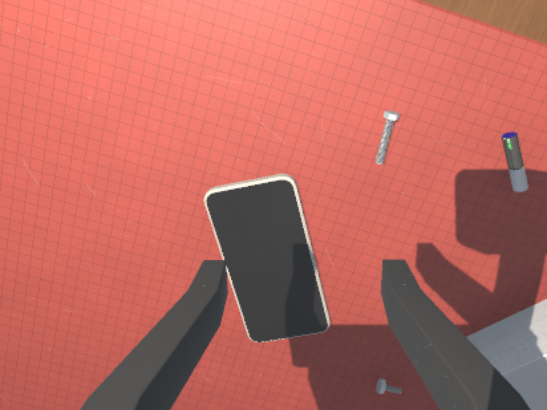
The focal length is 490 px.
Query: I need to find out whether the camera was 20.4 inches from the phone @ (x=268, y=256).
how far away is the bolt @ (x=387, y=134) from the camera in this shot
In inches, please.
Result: 13.3 inches.
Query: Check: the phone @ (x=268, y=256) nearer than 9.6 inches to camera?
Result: No.
